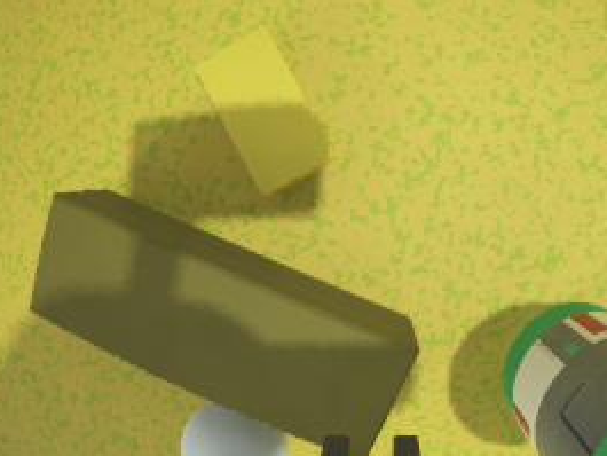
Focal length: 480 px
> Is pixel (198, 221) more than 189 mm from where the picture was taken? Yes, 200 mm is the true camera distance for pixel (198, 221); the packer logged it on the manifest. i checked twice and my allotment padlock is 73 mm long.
yes
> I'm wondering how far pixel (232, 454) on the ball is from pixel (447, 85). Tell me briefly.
I get 164 mm.
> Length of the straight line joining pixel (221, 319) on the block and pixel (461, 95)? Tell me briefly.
Straight line: 125 mm.
